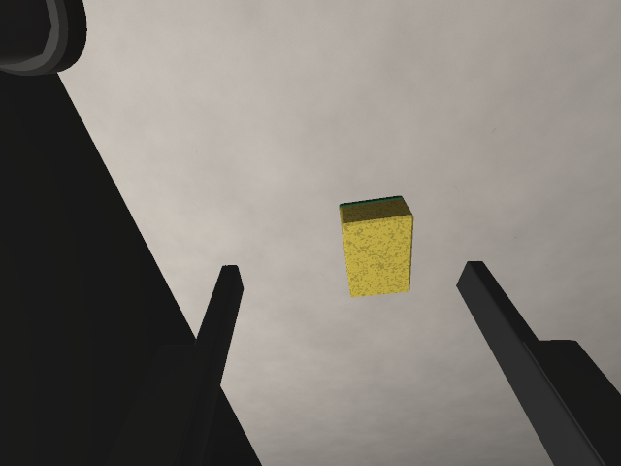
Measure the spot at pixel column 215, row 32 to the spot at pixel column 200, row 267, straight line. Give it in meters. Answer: 0.219 metres
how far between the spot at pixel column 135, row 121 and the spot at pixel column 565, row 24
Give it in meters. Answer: 0.31 metres
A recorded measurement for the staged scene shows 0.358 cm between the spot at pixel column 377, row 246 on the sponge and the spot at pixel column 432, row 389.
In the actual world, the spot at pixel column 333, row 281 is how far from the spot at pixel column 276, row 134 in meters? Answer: 0.172 metres
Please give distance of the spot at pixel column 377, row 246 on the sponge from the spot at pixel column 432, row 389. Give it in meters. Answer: 0.358 cm can't be right. It looks like about 0.358 metres.
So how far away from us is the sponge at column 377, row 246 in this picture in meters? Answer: 0.236 metres
